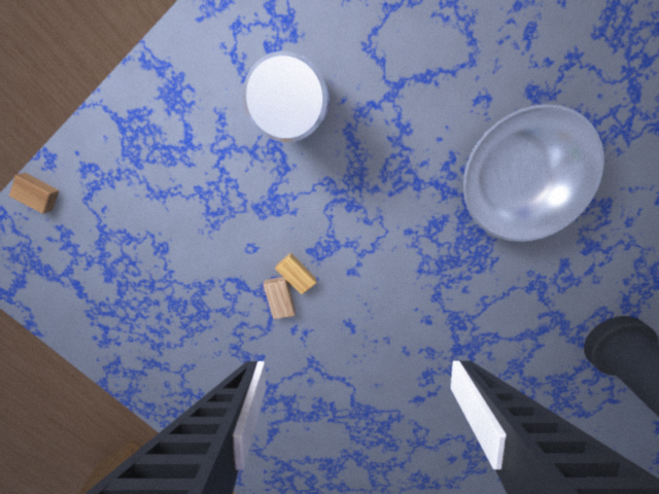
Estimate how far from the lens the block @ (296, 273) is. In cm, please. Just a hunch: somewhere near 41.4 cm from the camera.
Around 48.2 cm

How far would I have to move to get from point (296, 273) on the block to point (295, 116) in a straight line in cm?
Around 21.9 cm

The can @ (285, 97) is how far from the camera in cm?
Around 31.8 cm

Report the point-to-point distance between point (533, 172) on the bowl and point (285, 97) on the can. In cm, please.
Around 31.2 cm

